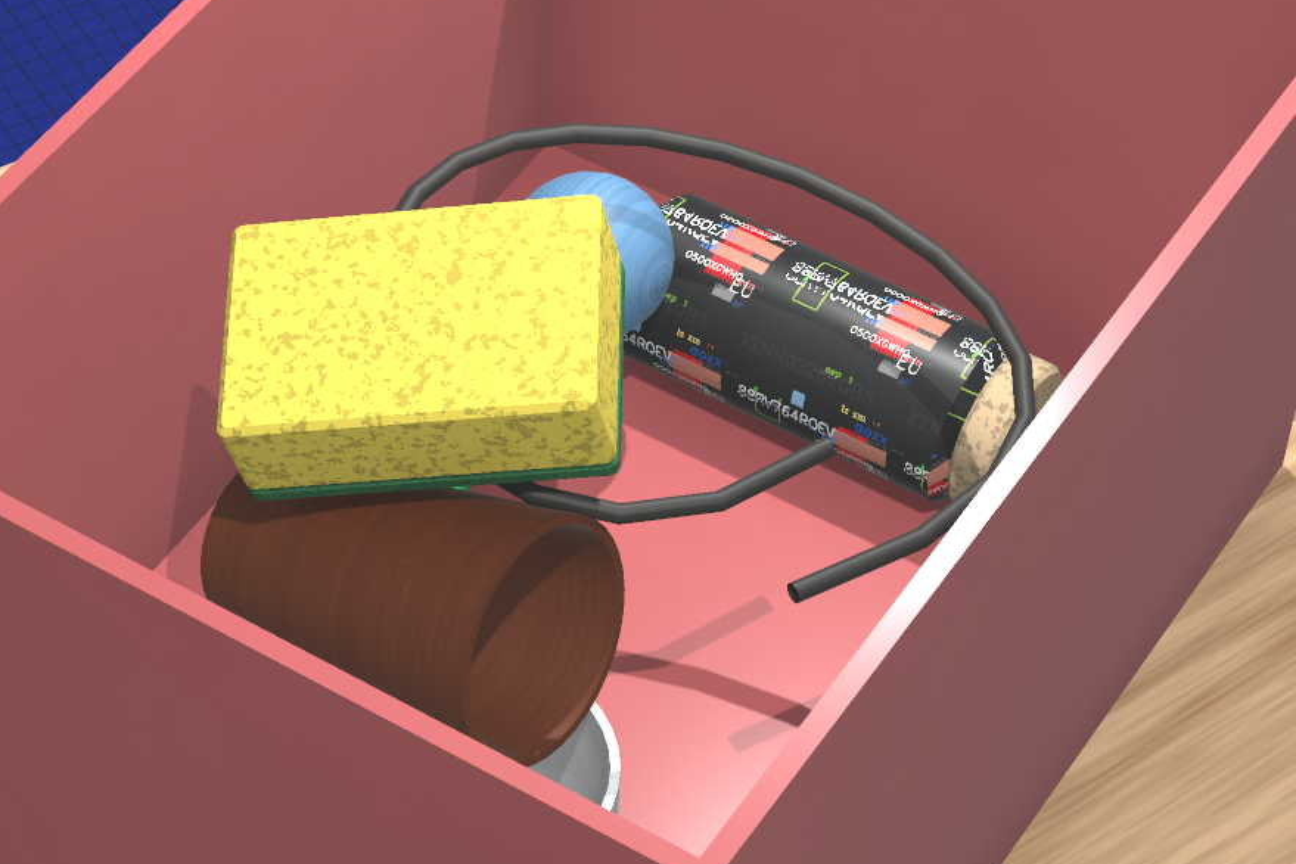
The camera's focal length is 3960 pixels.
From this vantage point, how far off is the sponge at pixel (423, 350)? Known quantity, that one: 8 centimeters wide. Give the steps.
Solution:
True span = 8.0 cm, as given
Opposite edges: (410, 212), (430, 487)
Apparent span = sqrt((430 - 410)^2 + (487 - 212)^2) = 276 px
Distance = focal length * true span / apparent span = 3960 * 8.0 / 276 = 114.8 cm
